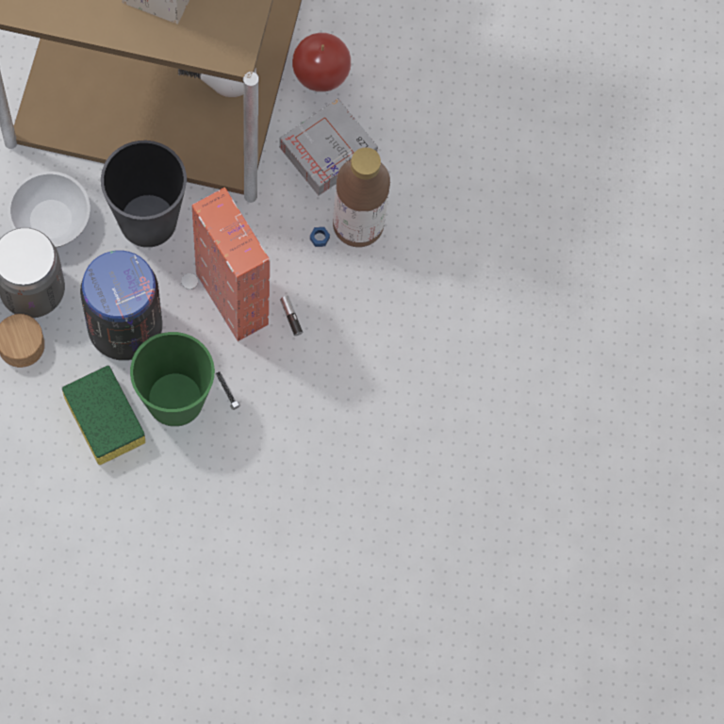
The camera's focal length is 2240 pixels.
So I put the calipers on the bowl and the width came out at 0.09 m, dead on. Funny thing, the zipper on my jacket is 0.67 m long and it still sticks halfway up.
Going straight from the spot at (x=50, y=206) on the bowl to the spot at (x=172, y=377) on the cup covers 0.25 m.
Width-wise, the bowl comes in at 0.09 m.
